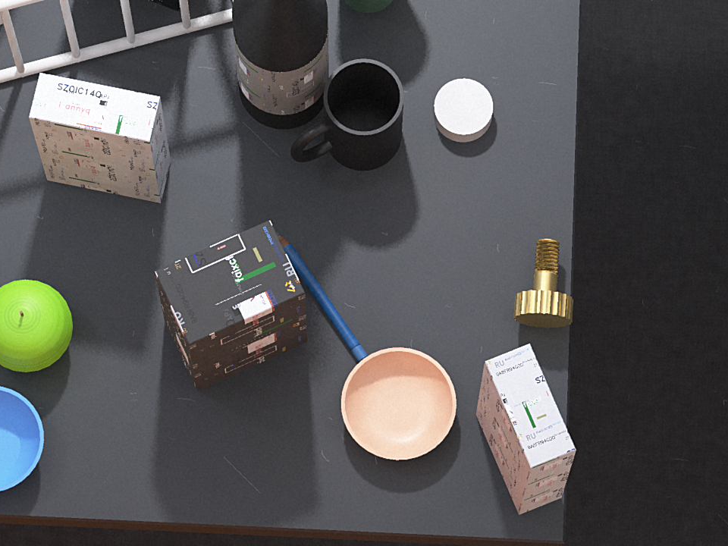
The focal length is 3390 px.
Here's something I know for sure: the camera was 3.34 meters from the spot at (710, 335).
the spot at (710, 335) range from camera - 3.34 meters
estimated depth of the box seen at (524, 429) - 2.3 meters
